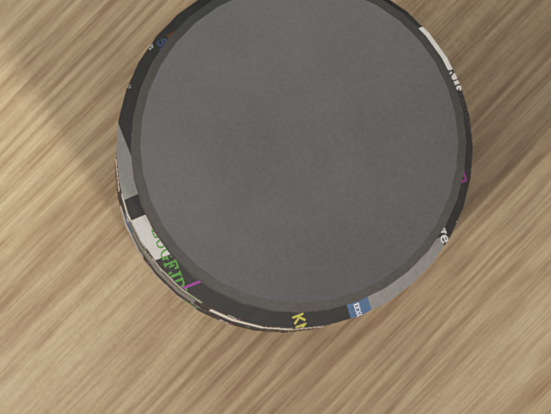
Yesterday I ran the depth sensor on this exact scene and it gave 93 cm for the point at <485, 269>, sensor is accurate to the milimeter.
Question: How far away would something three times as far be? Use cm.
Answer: 279

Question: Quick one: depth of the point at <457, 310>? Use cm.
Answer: 92.9

